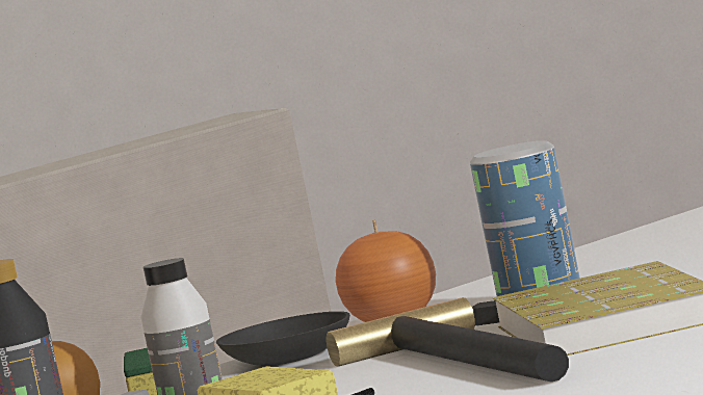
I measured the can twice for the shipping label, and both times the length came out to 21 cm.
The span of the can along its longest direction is 21 cm.
